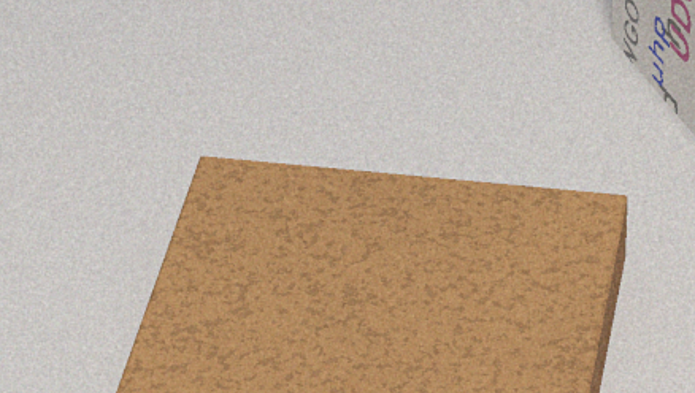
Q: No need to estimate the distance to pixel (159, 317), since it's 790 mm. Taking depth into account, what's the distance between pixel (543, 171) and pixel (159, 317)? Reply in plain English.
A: 121 mm
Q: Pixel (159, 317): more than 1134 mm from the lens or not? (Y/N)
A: N
